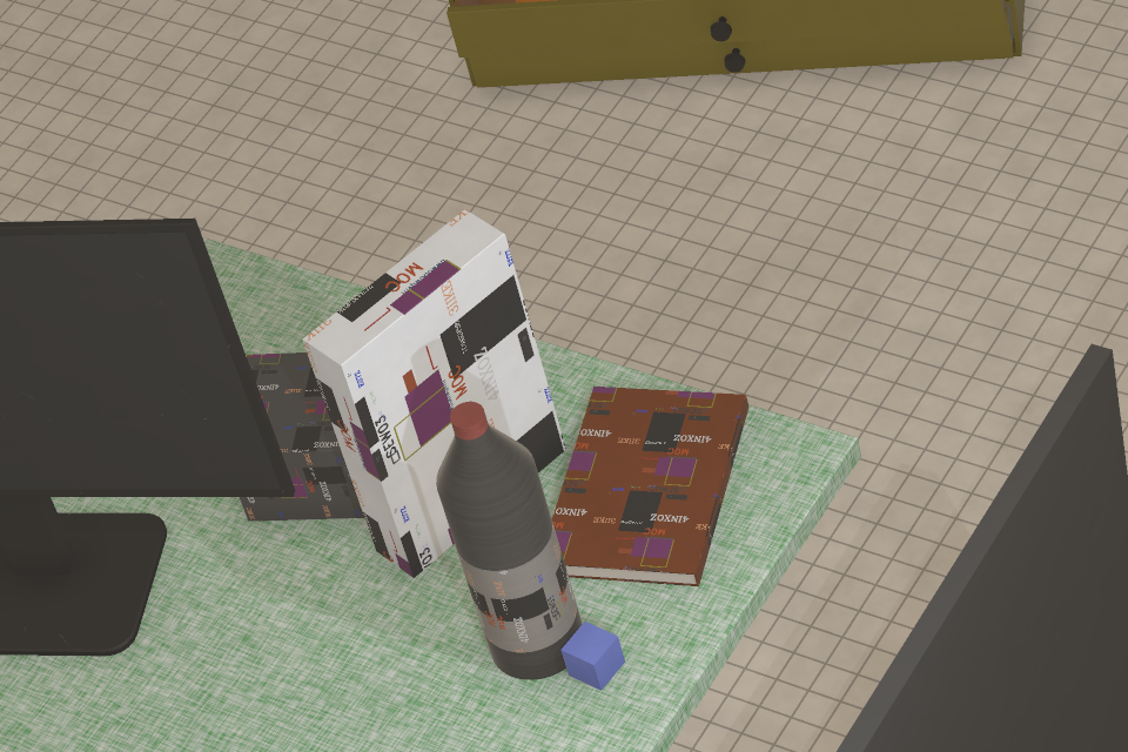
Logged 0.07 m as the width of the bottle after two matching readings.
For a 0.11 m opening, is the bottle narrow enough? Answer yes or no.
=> Yes
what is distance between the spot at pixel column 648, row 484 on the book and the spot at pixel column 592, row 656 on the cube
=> 0.18 m
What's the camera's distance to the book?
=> 2.82 m
